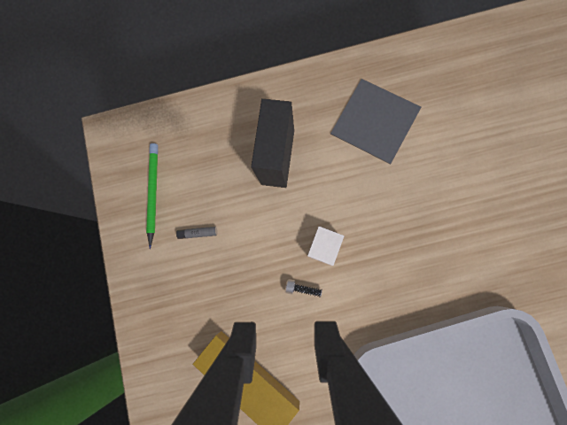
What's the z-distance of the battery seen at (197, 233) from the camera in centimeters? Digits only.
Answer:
38.7
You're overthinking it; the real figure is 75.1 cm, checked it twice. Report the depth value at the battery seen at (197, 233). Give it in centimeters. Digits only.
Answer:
75.1
